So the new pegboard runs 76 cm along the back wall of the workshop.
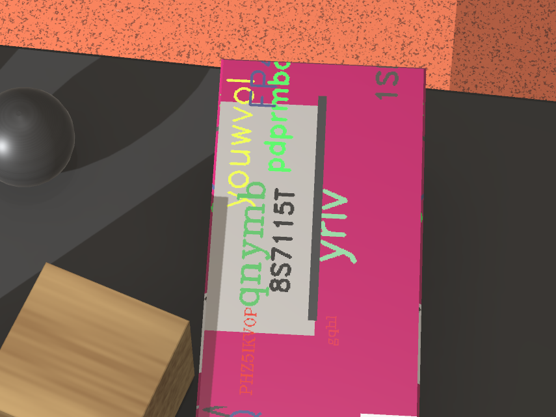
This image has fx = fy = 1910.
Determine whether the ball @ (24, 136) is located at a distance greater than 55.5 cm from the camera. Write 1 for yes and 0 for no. 1
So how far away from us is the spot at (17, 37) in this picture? Roughly 165 cm from the viewpoint.
